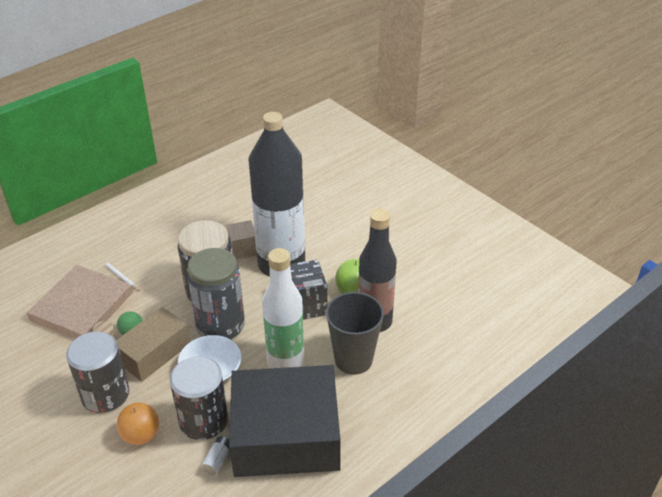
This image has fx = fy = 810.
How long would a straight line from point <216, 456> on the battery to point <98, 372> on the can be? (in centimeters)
20.9cm.

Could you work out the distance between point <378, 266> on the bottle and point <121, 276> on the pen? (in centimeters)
48.6cm.

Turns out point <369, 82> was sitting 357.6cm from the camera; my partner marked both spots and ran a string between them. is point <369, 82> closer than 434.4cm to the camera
Yes.

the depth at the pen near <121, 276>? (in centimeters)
143.8cm.

